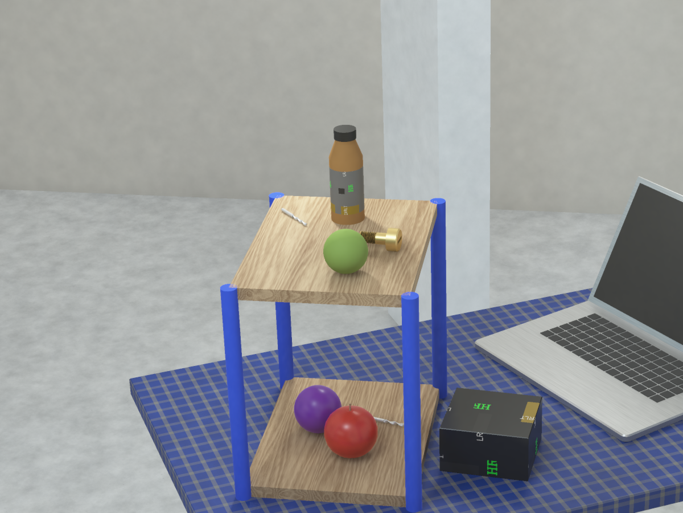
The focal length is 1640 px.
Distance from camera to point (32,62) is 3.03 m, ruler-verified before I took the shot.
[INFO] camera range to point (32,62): 3.03 m.
